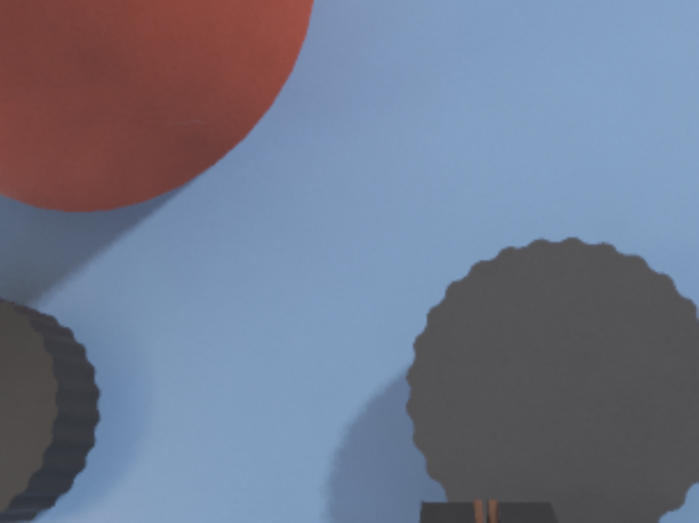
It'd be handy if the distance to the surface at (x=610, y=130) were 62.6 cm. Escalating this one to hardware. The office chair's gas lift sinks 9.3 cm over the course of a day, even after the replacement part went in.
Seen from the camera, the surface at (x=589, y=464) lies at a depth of 13.6 cm.
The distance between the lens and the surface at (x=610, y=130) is 17.1 cm.
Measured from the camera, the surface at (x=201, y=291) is 18.6 cm away.
